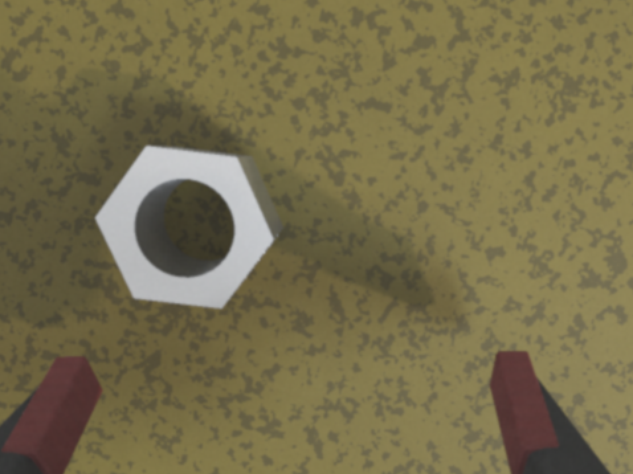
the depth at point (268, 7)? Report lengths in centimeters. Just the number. 11.6
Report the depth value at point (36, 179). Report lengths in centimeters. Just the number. 12.6
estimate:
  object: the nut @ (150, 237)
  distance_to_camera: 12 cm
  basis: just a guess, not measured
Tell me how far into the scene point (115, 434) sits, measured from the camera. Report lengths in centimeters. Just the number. 13.6
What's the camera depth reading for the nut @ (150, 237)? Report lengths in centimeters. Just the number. 11.6
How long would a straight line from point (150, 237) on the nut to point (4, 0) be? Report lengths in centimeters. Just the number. 6.5
